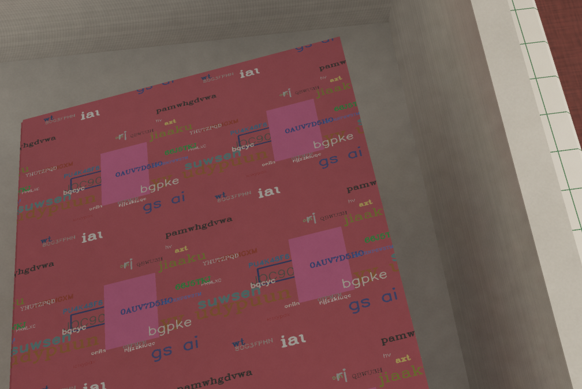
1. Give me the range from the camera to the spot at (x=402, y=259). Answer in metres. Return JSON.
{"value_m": 0.464}
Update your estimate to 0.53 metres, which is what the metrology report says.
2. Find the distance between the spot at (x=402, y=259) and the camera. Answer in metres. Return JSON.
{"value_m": 0.53}
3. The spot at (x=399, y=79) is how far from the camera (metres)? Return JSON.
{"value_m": 0.573}
